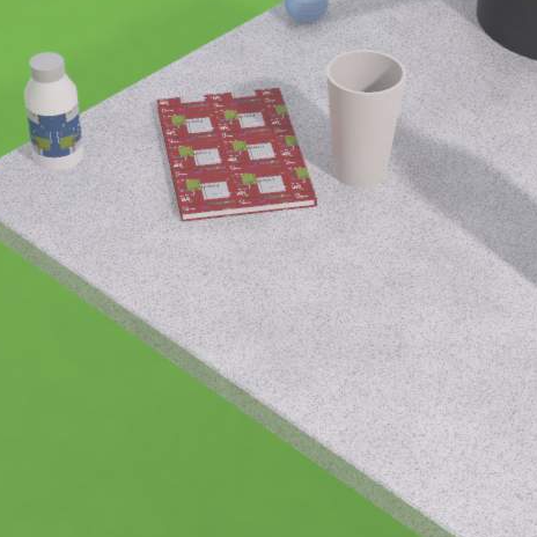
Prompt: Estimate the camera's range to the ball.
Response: 1404 millimeters

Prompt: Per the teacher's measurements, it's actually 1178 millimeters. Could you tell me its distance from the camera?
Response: 1178 millimeters

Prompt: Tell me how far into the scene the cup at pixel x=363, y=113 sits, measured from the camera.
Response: 973 millimeters

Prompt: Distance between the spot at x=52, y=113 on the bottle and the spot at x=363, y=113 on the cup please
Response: 235 millimeters

